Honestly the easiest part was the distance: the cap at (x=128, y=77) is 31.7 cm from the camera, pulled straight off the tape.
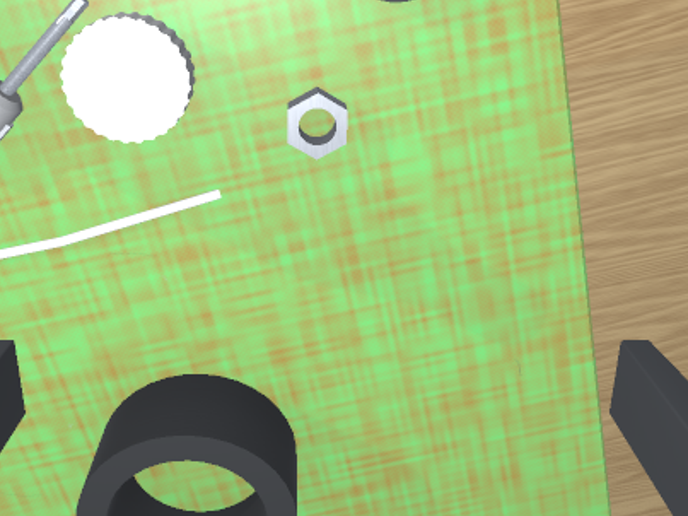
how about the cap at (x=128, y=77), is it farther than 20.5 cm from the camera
yep
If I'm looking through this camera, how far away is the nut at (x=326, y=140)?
around 34.1 cm
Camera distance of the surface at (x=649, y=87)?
around 125.3 cm
